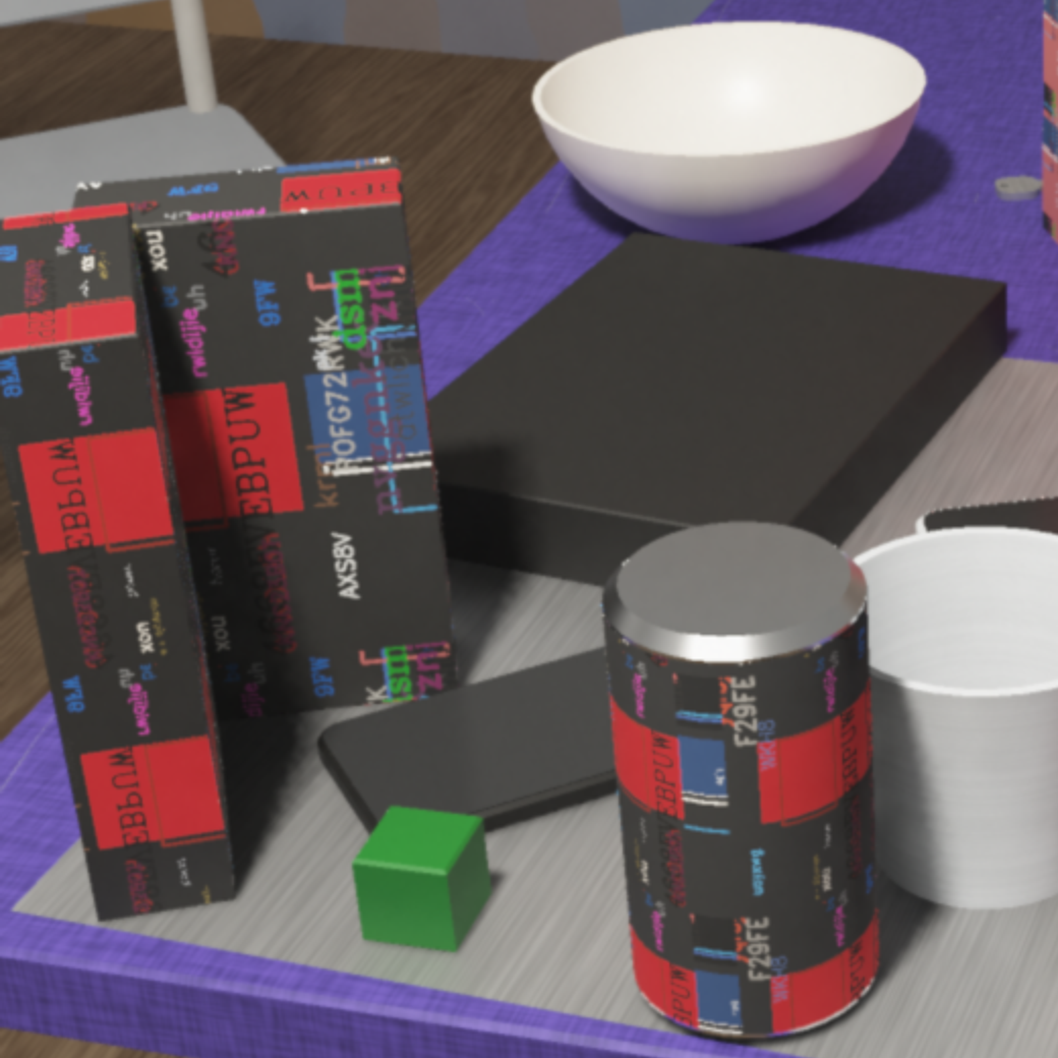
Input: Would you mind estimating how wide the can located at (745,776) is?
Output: For the can located at (745,776), the width is 2.5 inches.
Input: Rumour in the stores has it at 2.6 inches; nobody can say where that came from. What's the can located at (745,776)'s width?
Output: The can located at (745,776) has a width of 2.5 inches.
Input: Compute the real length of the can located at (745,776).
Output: The span of the can located at (745,776) along its longest direction is 5.2 inches.
